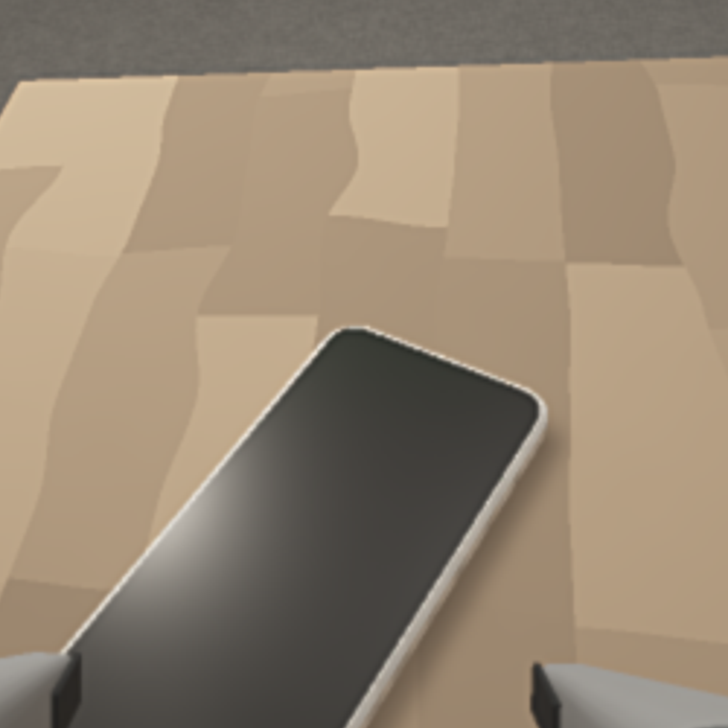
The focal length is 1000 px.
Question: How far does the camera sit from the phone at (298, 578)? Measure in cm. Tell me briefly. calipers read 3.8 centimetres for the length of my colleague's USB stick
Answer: It's about 24.3 centimetres away.

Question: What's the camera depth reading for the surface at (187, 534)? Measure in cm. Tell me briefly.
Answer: The depth is 25.4 centimetres.

